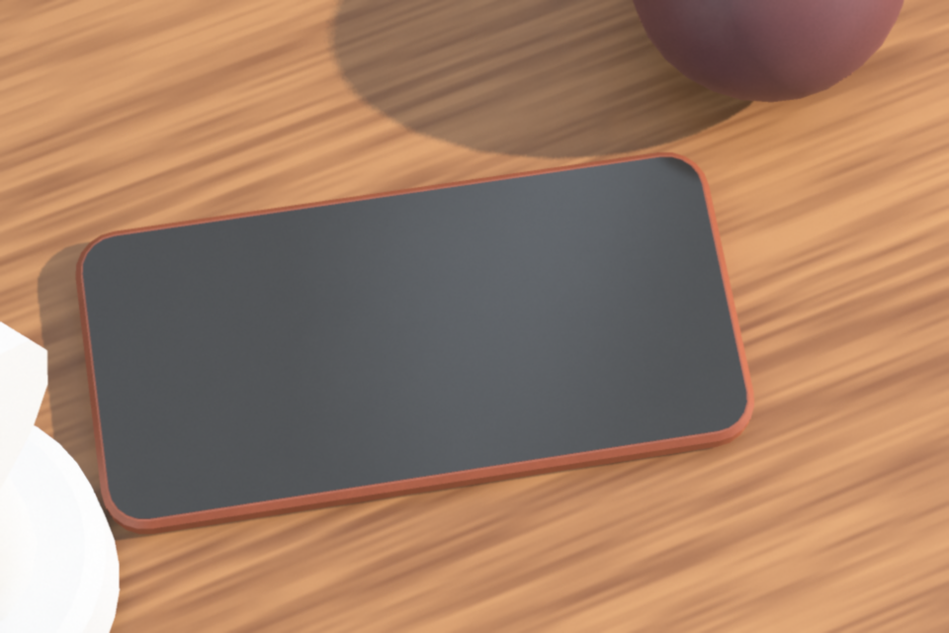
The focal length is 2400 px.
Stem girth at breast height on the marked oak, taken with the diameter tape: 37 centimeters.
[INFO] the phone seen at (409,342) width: 7.8 centimeters
